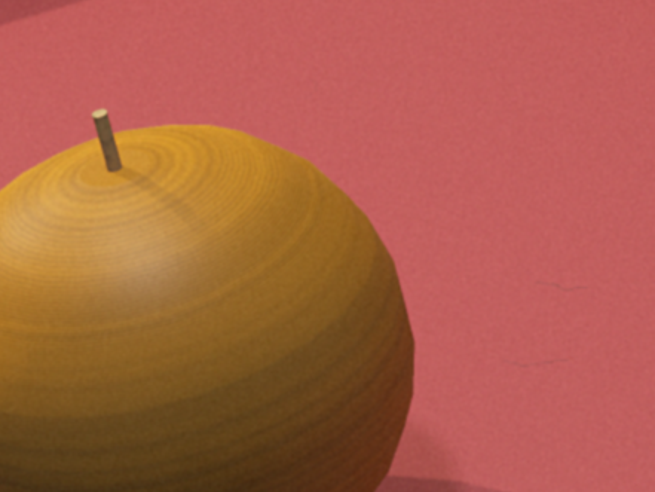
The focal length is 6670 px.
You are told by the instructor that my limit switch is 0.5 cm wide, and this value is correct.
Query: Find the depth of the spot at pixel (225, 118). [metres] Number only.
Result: 1.236
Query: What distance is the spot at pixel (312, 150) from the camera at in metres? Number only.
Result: 1.216
